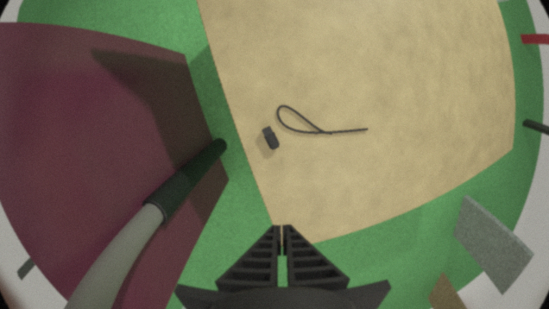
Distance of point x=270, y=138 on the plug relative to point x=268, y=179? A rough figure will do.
9 centimetres

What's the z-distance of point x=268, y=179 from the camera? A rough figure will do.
41 centimetres

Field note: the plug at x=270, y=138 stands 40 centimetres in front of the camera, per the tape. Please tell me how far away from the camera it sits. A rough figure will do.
40 centimetres

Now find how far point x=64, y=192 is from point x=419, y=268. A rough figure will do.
300 centimetres

